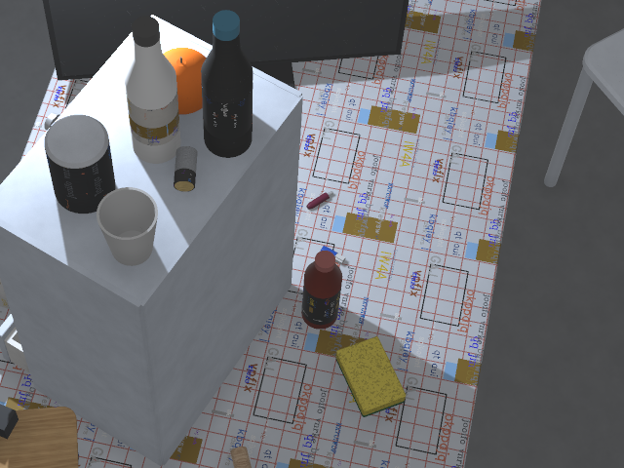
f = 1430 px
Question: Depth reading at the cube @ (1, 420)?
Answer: 1.92 m

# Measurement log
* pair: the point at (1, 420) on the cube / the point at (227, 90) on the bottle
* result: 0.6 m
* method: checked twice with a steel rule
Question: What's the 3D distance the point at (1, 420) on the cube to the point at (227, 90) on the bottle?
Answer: 0.6 m

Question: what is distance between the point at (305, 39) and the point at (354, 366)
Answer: 0.55 m

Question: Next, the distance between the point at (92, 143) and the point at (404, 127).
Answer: 0.89 m

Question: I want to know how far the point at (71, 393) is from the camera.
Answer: 2.07 m

